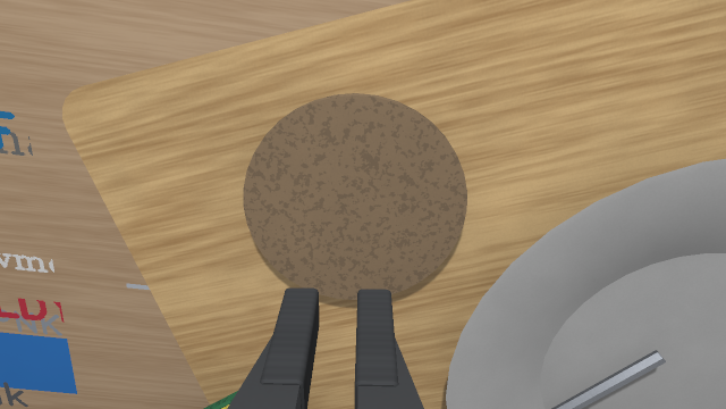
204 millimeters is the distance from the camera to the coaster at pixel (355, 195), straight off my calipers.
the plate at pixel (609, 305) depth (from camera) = 228 millimeters
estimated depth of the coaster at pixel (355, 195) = 204 millimeters
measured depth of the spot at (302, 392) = 102 millimeters
